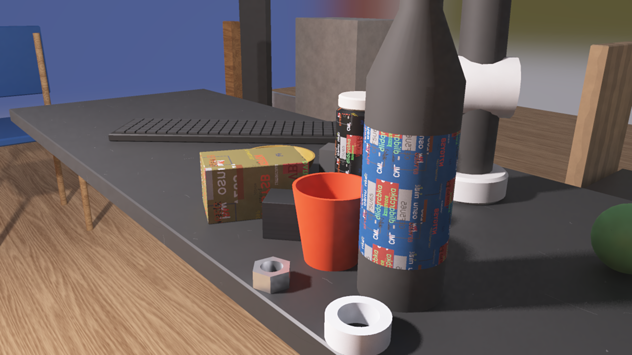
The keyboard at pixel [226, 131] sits 917 mm from the camera.
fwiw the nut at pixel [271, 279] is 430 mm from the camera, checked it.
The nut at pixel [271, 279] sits 430 mm from the camera.
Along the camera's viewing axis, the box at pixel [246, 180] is 565 mm out.
